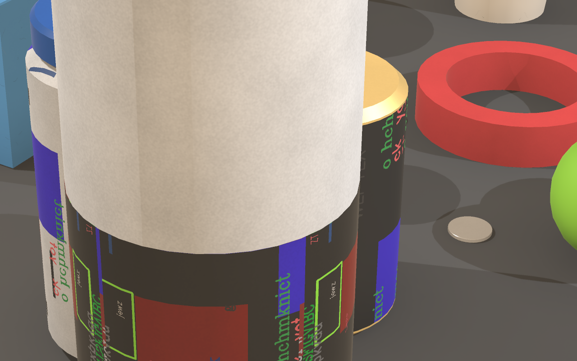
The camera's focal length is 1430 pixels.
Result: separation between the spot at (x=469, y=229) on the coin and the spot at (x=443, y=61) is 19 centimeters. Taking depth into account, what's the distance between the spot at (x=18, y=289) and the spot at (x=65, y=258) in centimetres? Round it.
11 centimeters

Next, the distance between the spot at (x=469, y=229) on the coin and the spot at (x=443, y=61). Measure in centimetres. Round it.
19 centimeters

